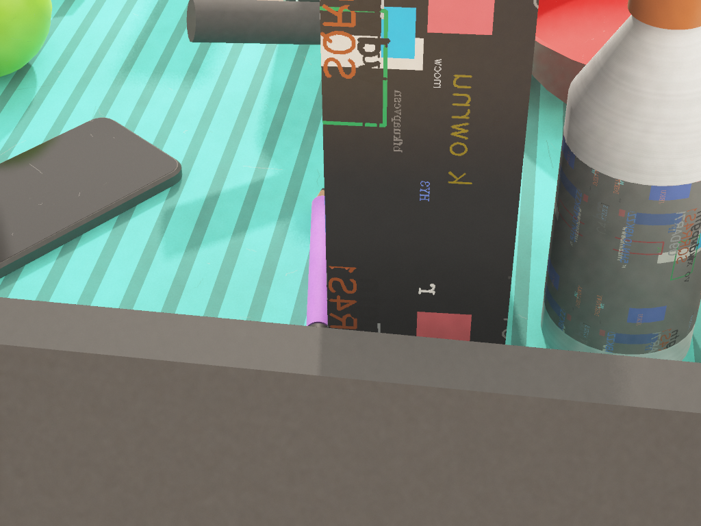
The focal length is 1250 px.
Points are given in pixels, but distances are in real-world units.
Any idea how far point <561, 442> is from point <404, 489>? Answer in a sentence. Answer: Measured point to point, point <561, 442> and point <404, 489> are 2 in apart.
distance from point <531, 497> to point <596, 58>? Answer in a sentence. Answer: Measured in 3D, the distance from point <531, 497> to point <596, 58> is 6.9 in.
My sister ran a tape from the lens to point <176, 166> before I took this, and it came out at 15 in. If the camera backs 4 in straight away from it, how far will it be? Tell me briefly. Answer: Going by the figure you gave, it's 19 in.
